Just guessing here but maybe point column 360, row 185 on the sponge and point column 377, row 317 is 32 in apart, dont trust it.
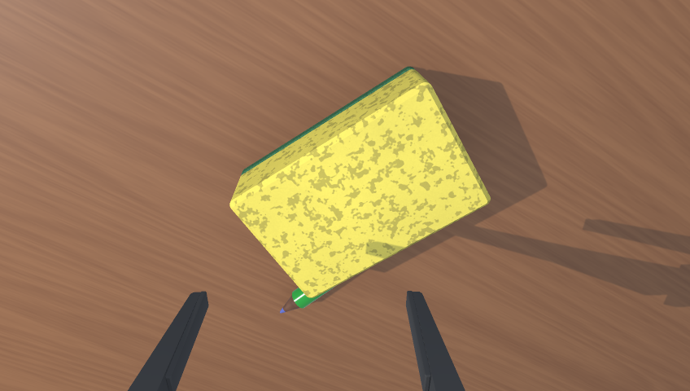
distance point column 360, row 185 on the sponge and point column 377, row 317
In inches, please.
4.4 in

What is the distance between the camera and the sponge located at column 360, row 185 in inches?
7.1 in

